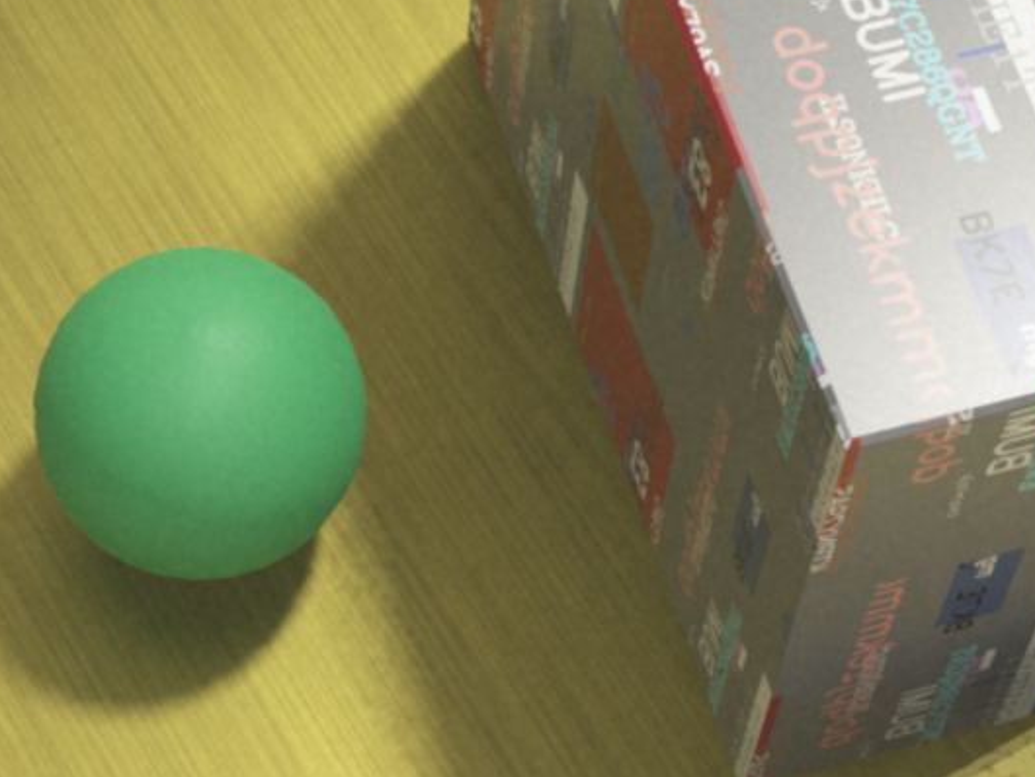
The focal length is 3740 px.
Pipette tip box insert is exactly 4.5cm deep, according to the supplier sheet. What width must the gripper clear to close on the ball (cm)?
My estimate is 3.9cm.
